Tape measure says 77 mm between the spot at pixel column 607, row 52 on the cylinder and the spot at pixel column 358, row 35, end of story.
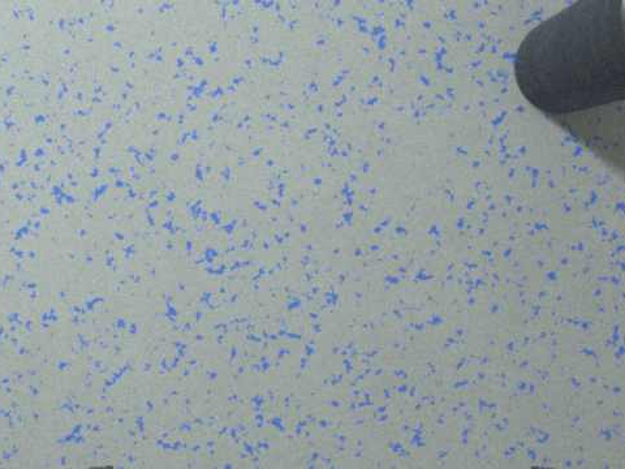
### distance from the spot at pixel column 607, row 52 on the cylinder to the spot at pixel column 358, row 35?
77 mm

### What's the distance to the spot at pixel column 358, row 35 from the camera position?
~200 mm

